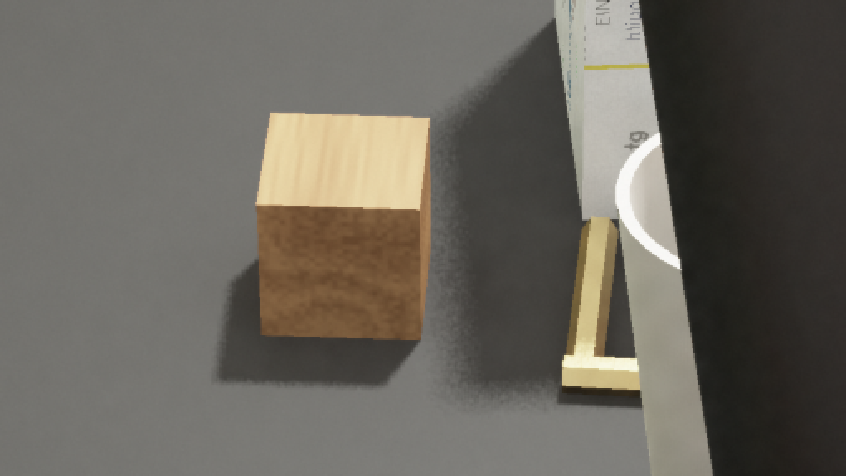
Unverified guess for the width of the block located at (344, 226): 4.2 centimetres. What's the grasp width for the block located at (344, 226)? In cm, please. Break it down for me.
Distance ≈ 112.9 cm
Edges: (258, 223), (431, 229)
Apparent span = √((431 - 258)² + (229 - 223)²) = 173 px
Focal length ≈ 4650 px
Physical span = distance × apparent span / focal length = 112.9 × 173 / 4650 = 4.2 cm
